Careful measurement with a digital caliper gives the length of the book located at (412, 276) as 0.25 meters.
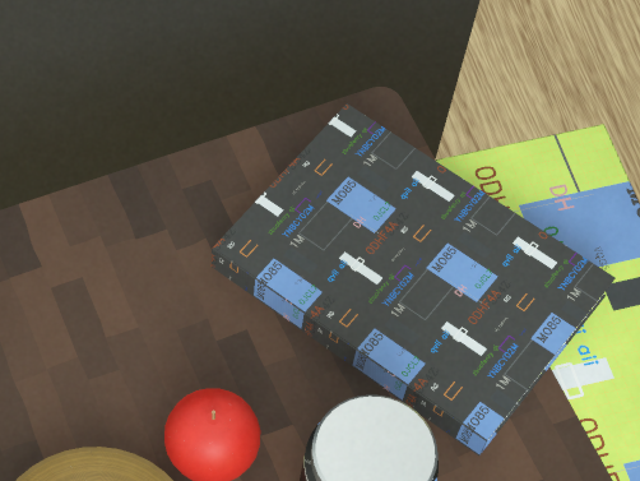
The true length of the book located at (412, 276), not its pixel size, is 0.25 meters.
